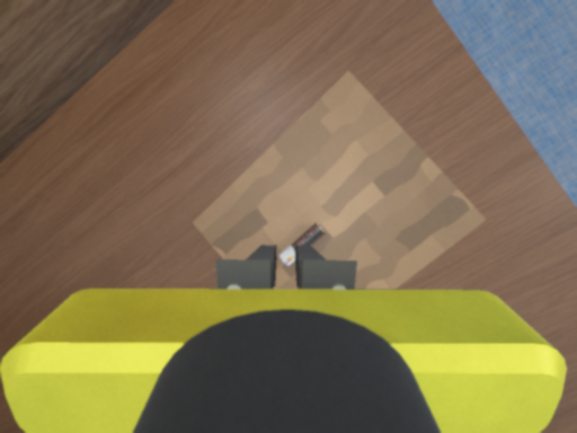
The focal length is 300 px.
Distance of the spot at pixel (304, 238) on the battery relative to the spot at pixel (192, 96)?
26.9 centimetres

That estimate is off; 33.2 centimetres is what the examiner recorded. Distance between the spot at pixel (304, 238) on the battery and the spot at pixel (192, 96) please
33.2 centimetres

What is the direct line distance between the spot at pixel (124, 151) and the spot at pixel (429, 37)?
57.6 centimetres

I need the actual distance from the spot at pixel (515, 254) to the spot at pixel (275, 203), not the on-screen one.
39.8 centimetres

